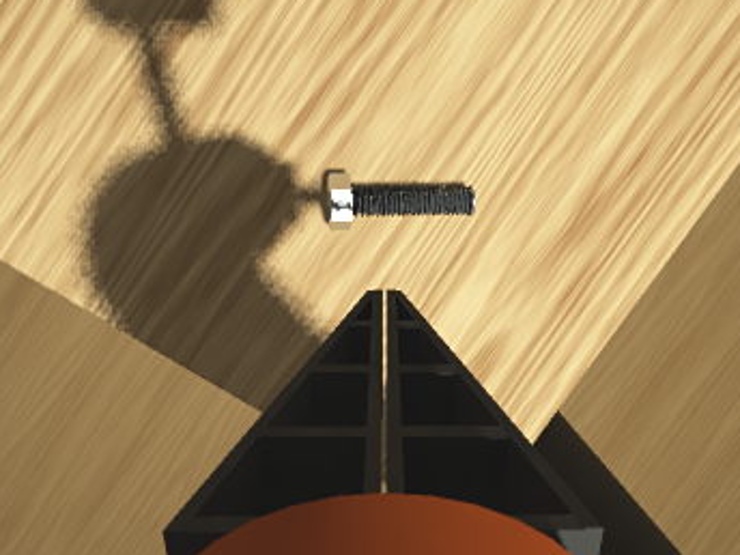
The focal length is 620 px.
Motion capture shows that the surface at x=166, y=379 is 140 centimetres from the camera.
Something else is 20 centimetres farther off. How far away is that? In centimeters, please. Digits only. 160
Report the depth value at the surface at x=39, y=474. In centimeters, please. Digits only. 142.7
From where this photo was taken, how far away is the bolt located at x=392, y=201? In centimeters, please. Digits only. 38.1
